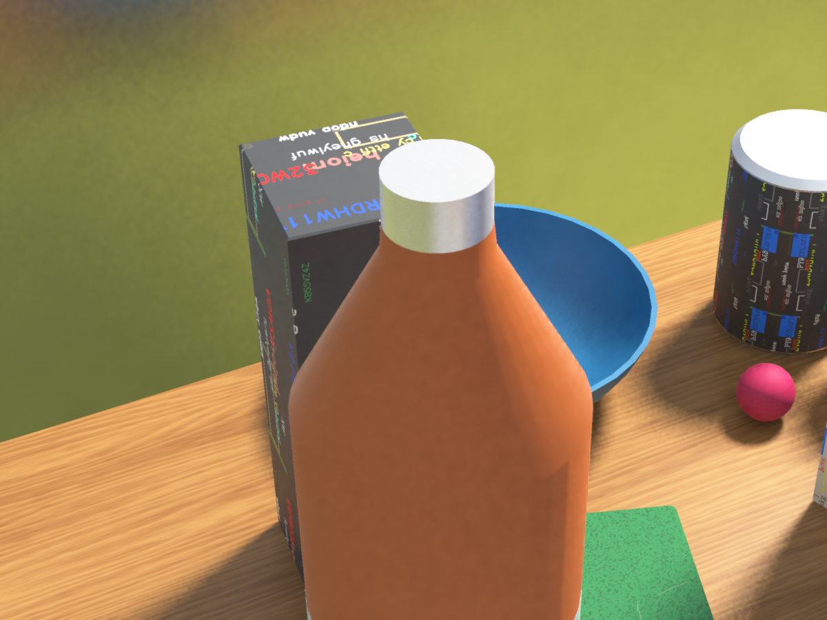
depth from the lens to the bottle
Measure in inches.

About 16.5 inches.

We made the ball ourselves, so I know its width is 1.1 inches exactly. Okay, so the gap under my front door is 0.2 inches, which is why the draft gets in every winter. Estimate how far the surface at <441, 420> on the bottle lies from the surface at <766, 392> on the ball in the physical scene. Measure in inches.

I get 15.1 inches.

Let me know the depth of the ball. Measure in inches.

That's 29.7 inches.

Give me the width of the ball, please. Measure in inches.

1.1 inches wide.

